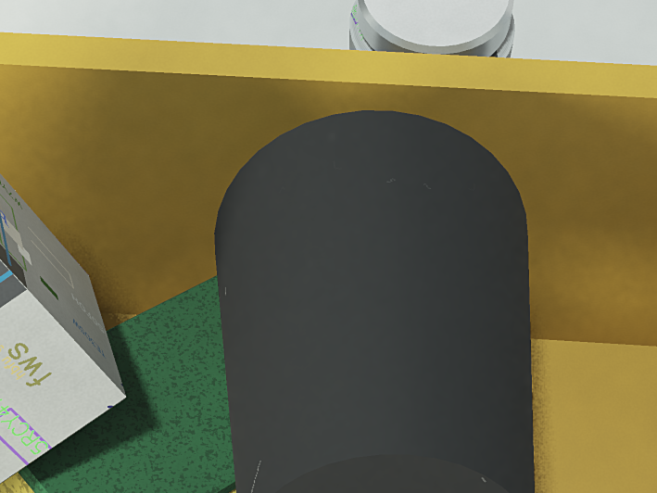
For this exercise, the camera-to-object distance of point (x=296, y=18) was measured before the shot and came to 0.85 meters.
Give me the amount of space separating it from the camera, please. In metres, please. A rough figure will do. I'll go with the given 0.85 meters.
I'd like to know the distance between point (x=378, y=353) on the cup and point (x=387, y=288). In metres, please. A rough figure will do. 0.03 meters
